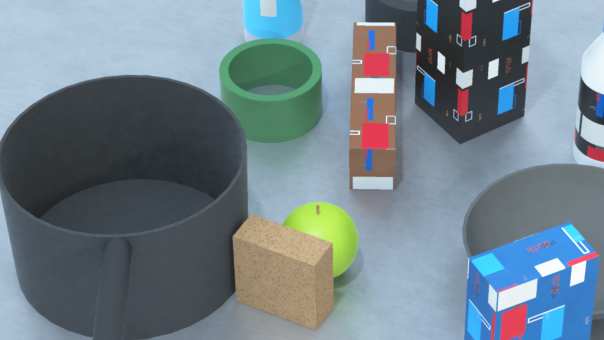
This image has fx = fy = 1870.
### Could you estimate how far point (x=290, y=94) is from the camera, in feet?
About 5.4 feet.

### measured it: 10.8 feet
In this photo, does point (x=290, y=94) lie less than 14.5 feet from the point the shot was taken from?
Yes.

